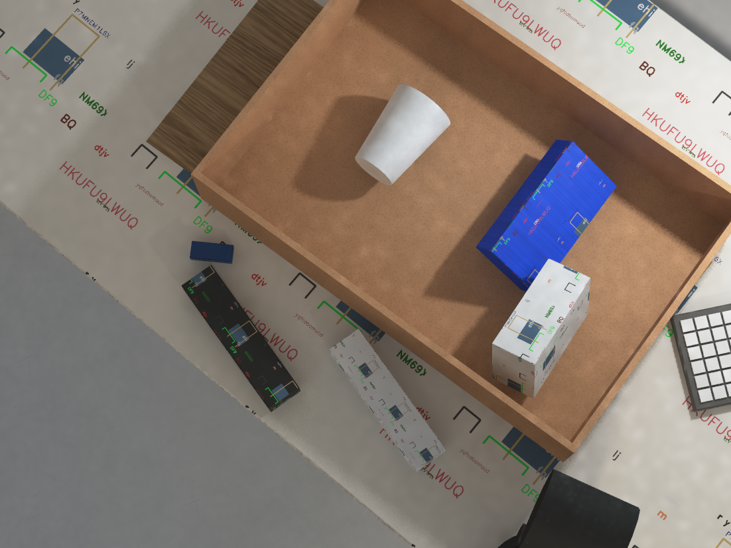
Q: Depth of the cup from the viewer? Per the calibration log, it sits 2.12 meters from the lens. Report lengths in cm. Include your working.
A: Depth ≈ 212.0 cm, as given
No estimate is needed, so the answer is 212.0 cm.
